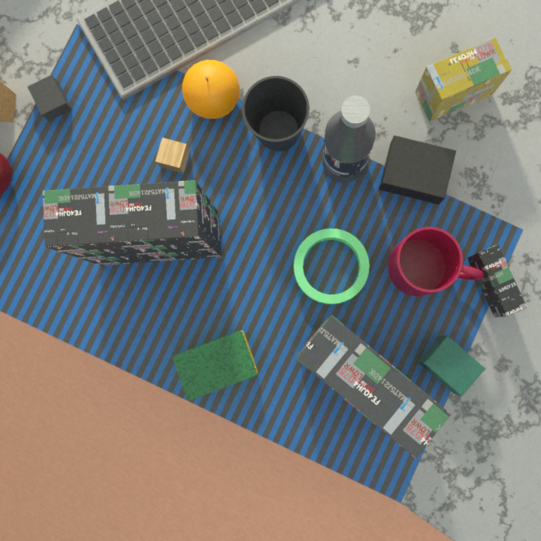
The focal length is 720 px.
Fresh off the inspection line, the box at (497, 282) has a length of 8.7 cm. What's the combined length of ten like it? That would be 87 cm.
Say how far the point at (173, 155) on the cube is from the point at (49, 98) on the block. It comes to 18.6 cm.
